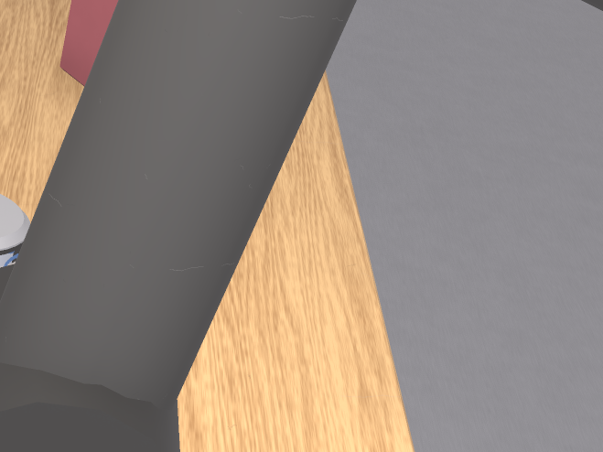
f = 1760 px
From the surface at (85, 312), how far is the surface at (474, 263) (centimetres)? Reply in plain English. Straight-line distance, the surface at (85, 312) to the surface at (474, 263): 246.5 centimetres.
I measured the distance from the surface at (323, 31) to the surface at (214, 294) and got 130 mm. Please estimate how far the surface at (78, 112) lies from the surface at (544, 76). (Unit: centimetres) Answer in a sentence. The segment joining the surface at (78, 112) and the surface at (544, 76) has a length of 378.5 centimetres.
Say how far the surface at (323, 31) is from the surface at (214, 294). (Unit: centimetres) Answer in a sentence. The Euclidean distance from the surface at (323, 31) to the surface at (214, 294) measures 13 centimetres.
